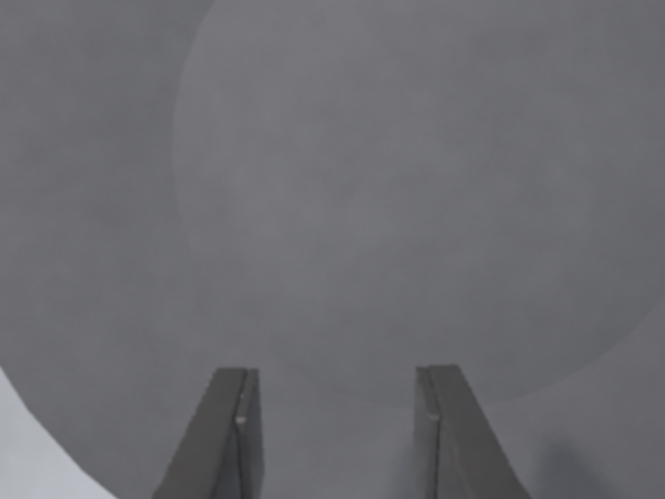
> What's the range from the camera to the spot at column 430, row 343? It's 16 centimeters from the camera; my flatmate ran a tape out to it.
16 centimeters.
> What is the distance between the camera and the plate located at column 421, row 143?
About 14 centimeters.
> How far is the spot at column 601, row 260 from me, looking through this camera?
About 15 centimeters.
